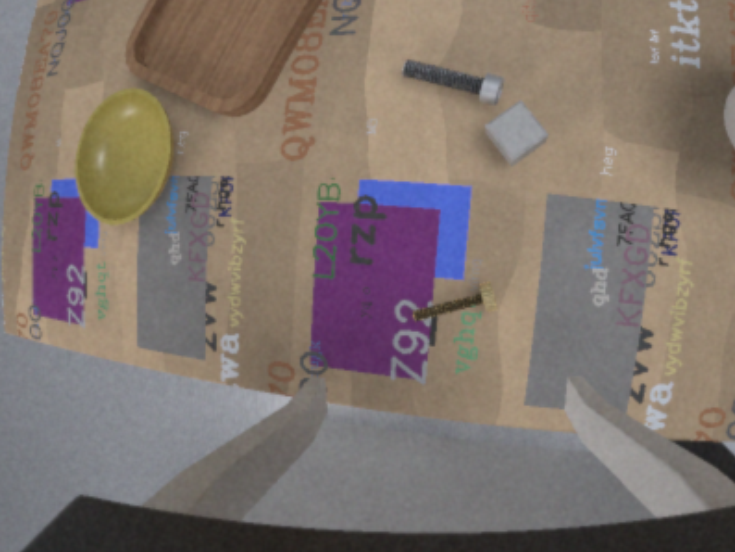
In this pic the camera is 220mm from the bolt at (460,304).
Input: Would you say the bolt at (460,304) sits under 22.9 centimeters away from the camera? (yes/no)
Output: yes
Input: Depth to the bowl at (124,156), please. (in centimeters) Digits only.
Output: 27.1
